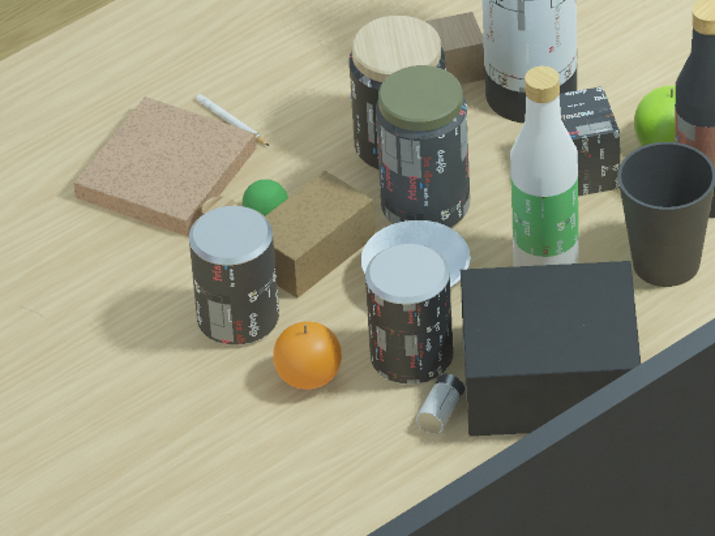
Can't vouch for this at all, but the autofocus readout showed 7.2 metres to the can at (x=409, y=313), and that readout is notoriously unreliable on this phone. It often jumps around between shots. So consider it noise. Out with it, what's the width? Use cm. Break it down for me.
Distance from the camera ≈ 376.0 cm
Endpoints: (368, 316), (450, 312)
Apparent span = √((450 - 368)² + (316 - 312)²) = 82 px
Focal length ≈ 4290 px
Actual span = distance from the camera × apparent span / focal length = 376.0 × 82 / 4290 = 7.2 cm
